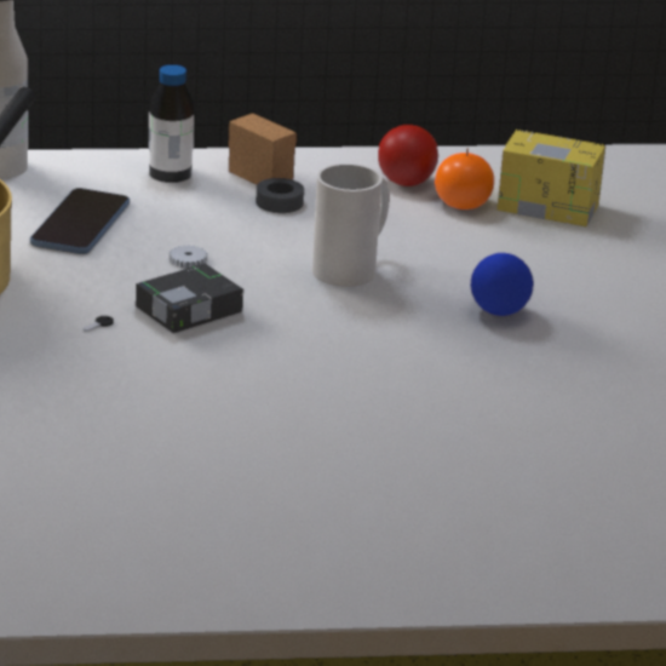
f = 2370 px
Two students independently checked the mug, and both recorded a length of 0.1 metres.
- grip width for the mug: 0.06 metres
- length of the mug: 0.1 metres
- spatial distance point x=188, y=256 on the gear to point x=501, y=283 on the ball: 0.27 metres
